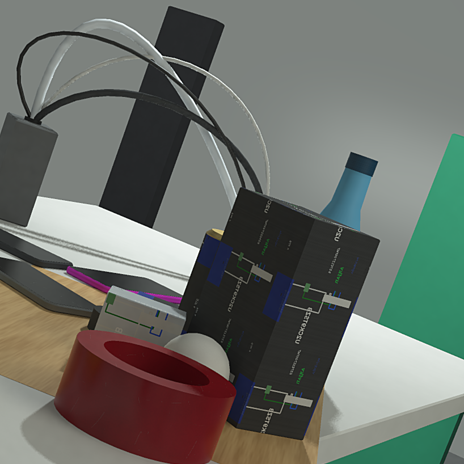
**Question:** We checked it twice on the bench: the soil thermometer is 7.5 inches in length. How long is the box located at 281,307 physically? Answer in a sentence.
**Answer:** I'd say 6.9 inches.

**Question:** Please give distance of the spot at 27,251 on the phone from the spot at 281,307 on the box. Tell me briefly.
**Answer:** 18.8 inches or so.

